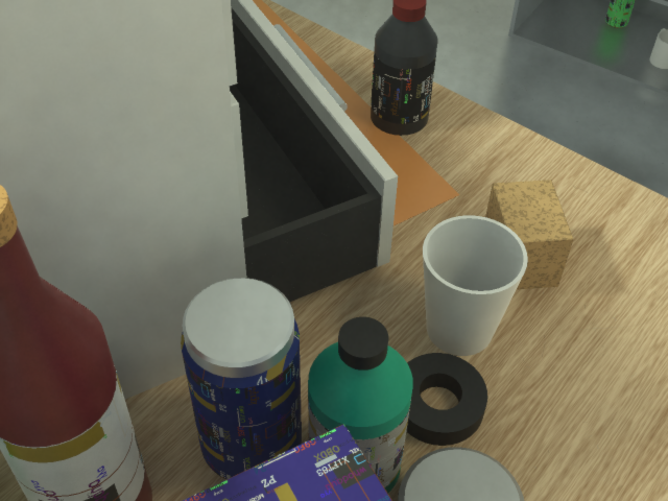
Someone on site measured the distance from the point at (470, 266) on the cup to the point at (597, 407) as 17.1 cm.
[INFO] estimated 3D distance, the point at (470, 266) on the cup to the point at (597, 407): 17.1 cm
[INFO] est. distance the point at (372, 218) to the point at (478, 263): 10.9 cm
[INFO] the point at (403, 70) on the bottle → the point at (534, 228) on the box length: 24.3 cm
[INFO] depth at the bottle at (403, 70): 97 cm
